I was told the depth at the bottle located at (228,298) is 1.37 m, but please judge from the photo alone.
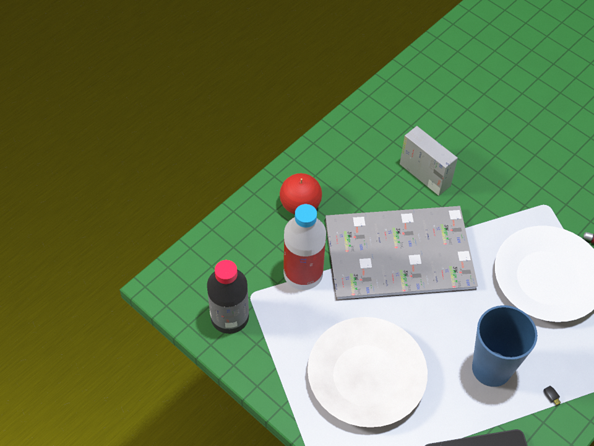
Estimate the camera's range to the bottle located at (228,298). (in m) It's 1.36 m away.
